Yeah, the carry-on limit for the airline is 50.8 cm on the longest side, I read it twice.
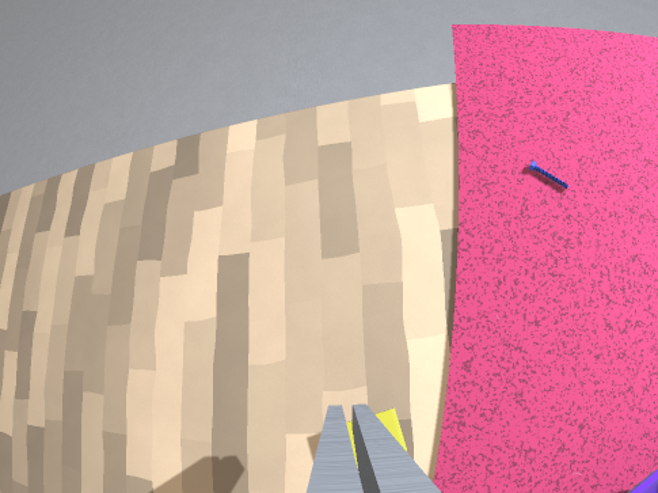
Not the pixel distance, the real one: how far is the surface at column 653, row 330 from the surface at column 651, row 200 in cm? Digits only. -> 6.5
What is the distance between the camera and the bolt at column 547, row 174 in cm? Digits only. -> 18.6
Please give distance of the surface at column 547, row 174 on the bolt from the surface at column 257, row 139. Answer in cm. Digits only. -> 16.3
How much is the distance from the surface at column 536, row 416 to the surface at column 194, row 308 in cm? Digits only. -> 17.6
